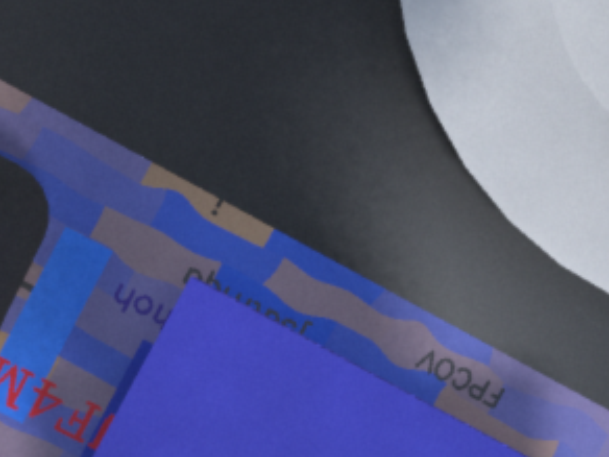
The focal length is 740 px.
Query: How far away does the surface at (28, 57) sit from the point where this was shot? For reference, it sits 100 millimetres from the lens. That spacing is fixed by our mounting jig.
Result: 100 millimetres.
